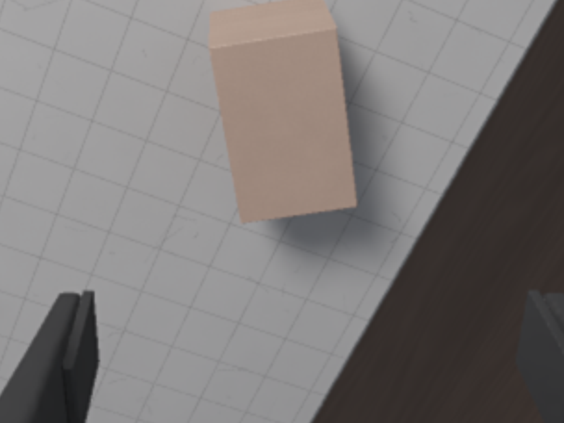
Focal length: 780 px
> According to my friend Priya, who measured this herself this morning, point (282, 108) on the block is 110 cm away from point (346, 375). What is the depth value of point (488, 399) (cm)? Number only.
134.5
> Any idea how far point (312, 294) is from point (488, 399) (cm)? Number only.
109.6
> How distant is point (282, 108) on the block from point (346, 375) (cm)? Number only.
110
